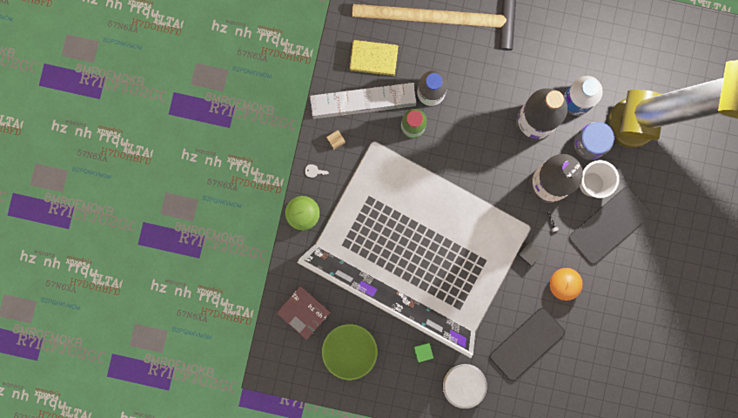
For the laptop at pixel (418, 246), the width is 0.4 meters.
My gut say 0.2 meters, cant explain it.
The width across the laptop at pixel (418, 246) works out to 0.4 meters.
